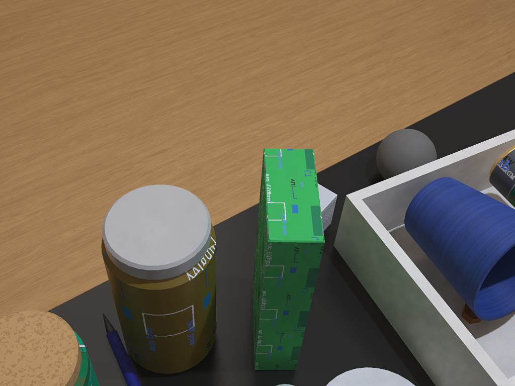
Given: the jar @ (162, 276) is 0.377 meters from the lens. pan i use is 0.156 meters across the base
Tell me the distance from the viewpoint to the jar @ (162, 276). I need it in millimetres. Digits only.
377
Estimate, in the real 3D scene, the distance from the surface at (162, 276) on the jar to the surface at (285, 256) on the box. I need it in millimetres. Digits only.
79
